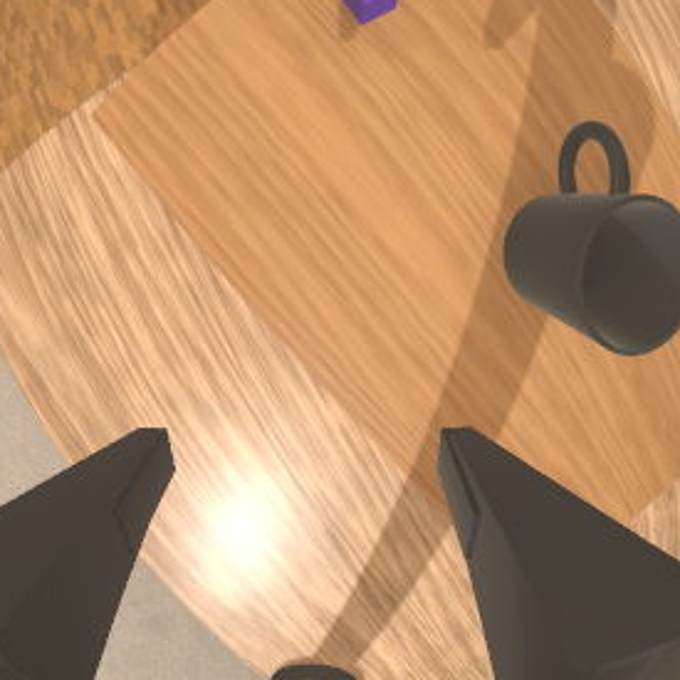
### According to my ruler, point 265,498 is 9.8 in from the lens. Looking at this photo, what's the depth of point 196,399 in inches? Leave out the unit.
9.1

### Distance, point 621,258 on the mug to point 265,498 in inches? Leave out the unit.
8.9

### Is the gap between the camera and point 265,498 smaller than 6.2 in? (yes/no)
no

